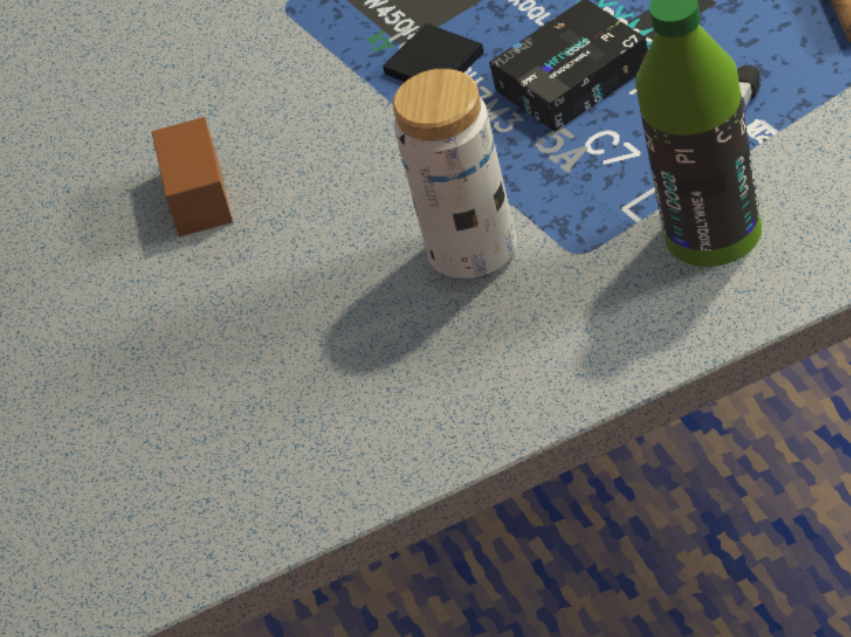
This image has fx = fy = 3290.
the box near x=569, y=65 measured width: 0.1 metres
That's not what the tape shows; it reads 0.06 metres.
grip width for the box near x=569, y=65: 0.06 metres
